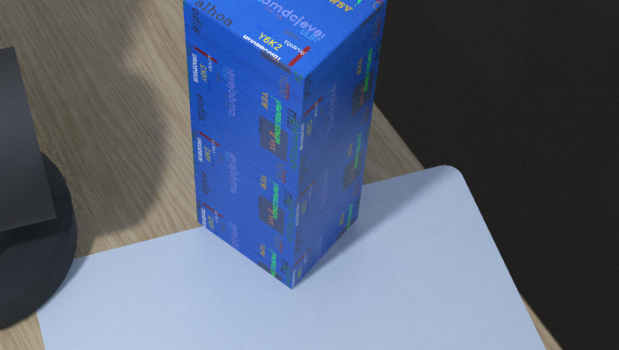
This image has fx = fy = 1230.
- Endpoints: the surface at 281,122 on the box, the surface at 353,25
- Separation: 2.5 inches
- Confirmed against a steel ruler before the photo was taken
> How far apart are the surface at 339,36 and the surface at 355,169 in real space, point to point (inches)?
Straight line: 5.7 inches.
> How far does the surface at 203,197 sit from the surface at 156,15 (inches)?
It comes to 7.4 inches.
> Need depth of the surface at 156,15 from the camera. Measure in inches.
It's 34.9 inches away.
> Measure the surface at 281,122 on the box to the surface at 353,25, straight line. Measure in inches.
Straight line: 2.5 inches.
